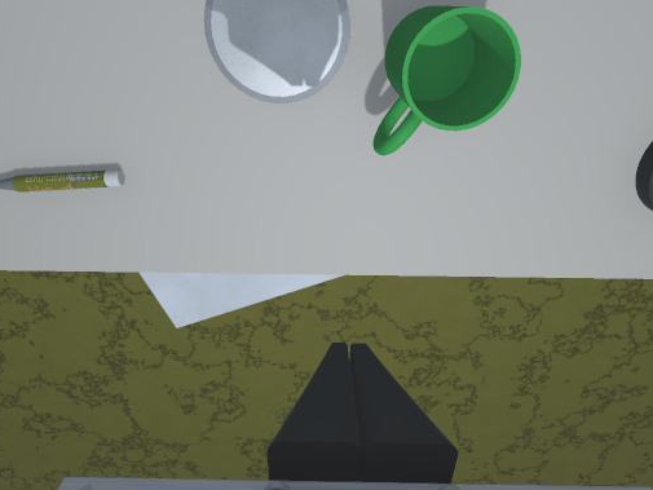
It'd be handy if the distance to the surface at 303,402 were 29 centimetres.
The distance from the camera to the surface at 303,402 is 10 centimetres.
